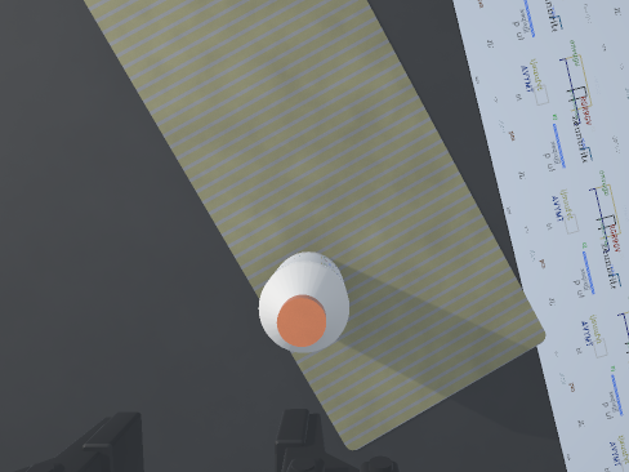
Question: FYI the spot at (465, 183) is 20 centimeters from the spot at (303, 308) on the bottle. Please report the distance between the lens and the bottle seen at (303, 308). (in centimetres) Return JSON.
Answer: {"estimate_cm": 26.9}

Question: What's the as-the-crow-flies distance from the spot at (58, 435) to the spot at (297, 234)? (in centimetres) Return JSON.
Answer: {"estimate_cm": 24.7}

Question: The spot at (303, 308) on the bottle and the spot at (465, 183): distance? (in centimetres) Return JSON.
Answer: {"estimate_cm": 20}

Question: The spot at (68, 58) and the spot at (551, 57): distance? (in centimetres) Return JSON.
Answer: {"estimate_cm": 109.4}

